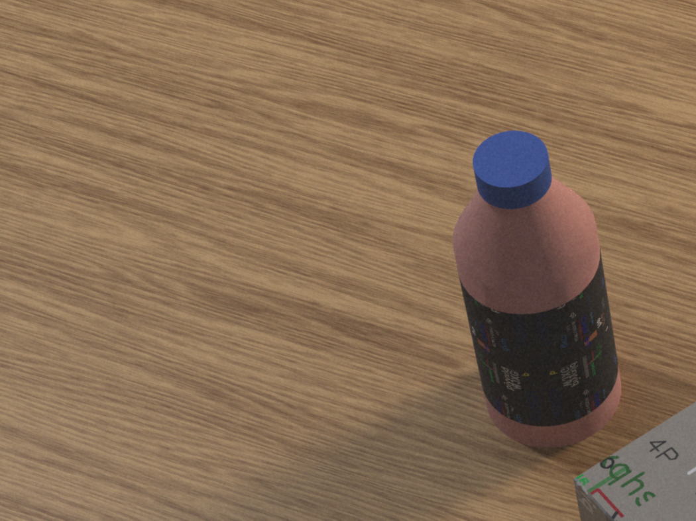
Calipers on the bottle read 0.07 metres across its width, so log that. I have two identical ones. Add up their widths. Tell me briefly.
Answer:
It works out to 0.14 metres.
